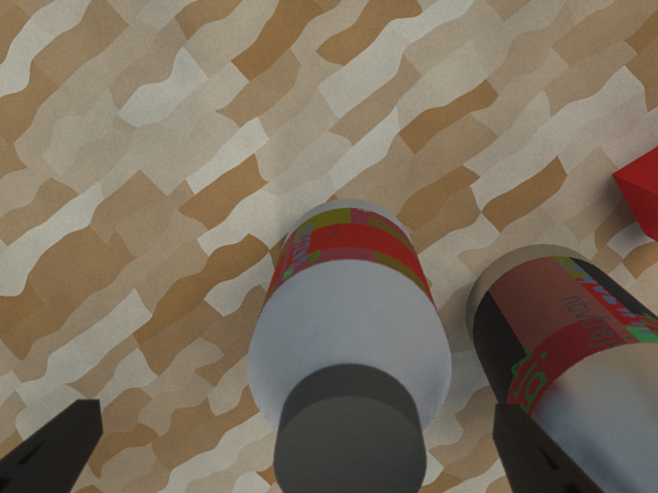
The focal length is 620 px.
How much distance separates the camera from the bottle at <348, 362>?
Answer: 130 millimetres
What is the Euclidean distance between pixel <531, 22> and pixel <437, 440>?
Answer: 166 millimetres
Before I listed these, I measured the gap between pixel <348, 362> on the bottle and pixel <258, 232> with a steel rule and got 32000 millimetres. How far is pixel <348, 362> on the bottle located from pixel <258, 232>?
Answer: That 32000 millimetres doesn't fit this picture. I'd estimate 112 millimetres.
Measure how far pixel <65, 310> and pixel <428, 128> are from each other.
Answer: 157 millimetres
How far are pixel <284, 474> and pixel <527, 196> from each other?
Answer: 148 millimetres
